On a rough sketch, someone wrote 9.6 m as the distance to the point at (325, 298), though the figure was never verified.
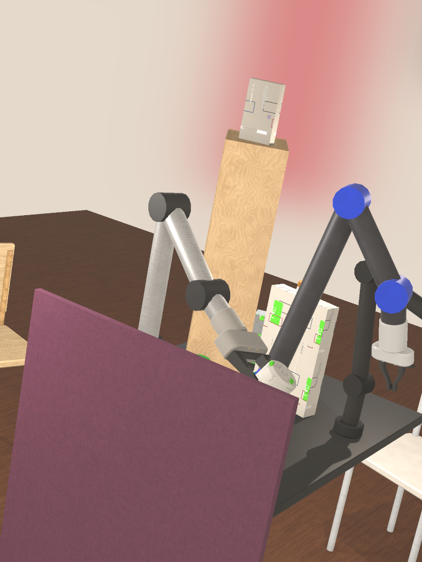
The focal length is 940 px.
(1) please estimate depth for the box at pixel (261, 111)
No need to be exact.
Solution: 2.6 m
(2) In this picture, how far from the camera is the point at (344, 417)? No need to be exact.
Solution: 2.6 m
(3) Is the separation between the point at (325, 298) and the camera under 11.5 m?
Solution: Yes
